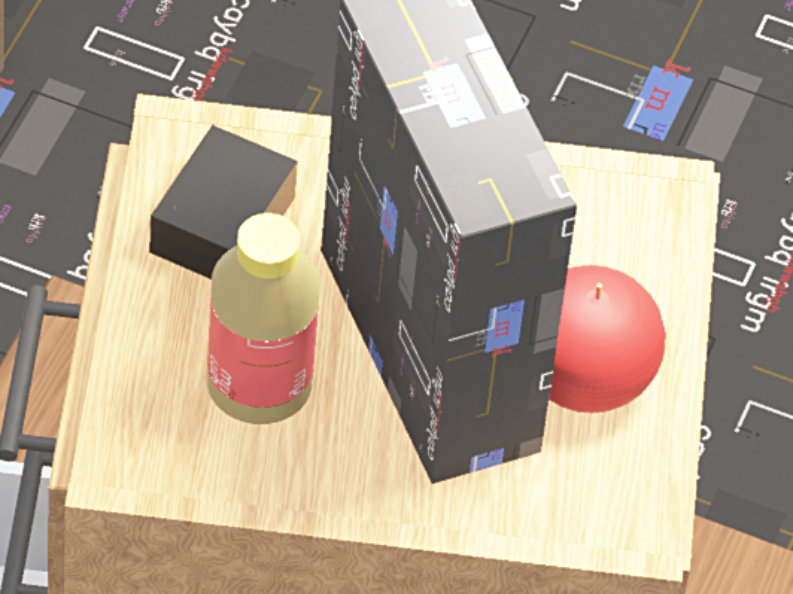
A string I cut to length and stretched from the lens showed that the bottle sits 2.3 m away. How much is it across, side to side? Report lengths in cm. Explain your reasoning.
Distance from the camera ~ 230.0 cm (your figure)
Edge pixels: (210, 315), (316, 322)
Size in the image = sqrt((316 - 210)**2 + (322 - 315)**2) = 106 px
Focal length ~ 4760 px
Real size = distance from the camera * size in the image / focal length = 230.0 * 106 / 4760 = 5.1 cm
